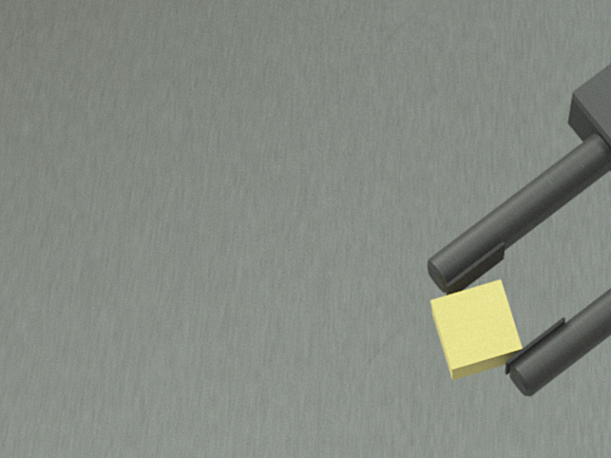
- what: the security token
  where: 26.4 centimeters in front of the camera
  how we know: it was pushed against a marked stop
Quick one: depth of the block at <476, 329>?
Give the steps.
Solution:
True span ≈ 1.9 cm
Edge pixels: (441, 340), (512, 319)
Apparent span = √((512 − 441)² + (340 − 319)²) = 74 px
Focal length ≈ 1950 px
Depth = focal length × true span ÷ apparent span = 1950 × 1.9 ÷ 74 = 50.1 cm
